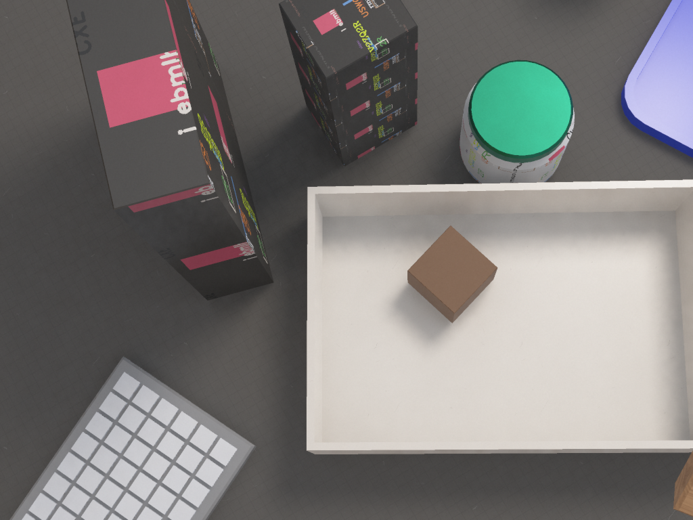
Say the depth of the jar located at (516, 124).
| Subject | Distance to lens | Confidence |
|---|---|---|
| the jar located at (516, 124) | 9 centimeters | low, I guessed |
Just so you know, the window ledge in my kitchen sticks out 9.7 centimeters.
85.1 centimeters
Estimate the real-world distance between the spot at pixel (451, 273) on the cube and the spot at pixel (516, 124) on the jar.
12.4 centimeters
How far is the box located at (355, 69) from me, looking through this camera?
76.5 centimeters
